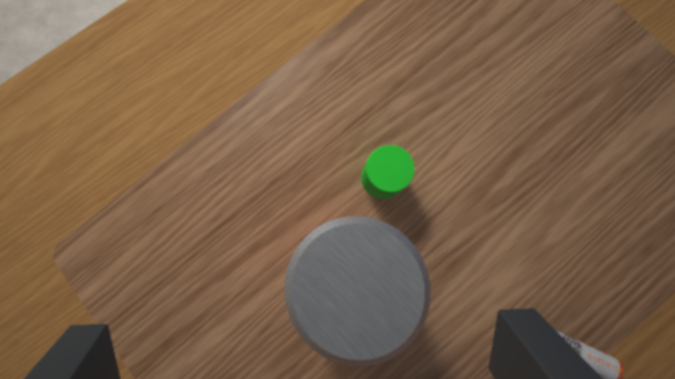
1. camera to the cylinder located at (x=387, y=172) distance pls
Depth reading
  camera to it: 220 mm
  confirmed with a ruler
220 mm
